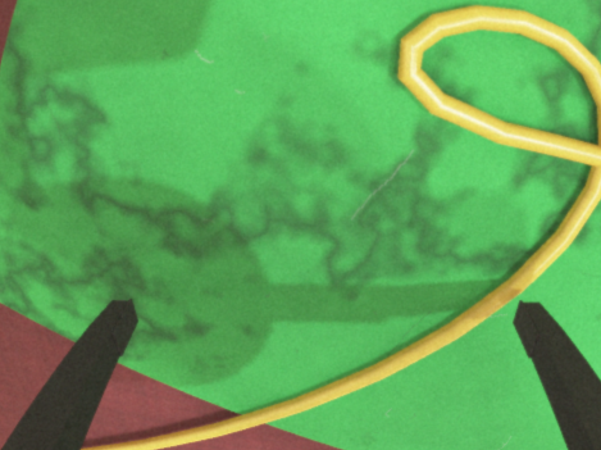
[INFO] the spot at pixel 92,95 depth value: 104 millimetres
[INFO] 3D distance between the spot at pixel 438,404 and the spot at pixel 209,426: 86 millimetres
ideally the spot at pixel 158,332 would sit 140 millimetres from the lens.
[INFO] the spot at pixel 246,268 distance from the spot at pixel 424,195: 52 millimetres
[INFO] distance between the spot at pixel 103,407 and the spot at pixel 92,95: 131 millimetres
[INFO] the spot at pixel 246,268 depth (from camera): 127 millimetres
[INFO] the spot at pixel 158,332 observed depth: 142 millimetres
